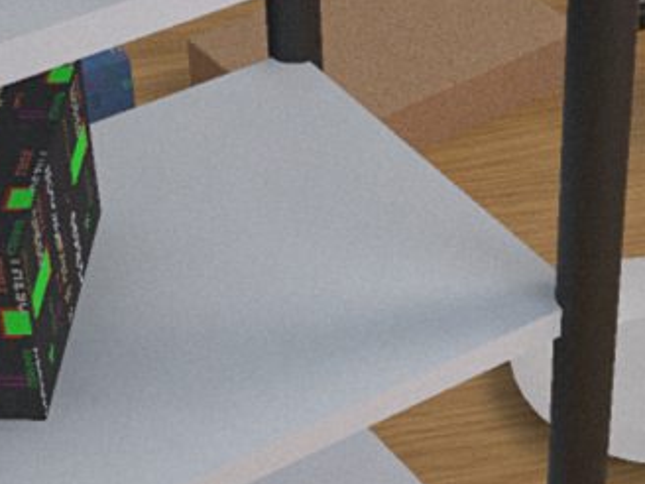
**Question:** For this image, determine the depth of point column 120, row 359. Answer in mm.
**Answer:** 673mm

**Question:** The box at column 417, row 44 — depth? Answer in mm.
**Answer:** 1093mm

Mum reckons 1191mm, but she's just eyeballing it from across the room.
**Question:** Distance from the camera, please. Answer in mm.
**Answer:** 1093mm

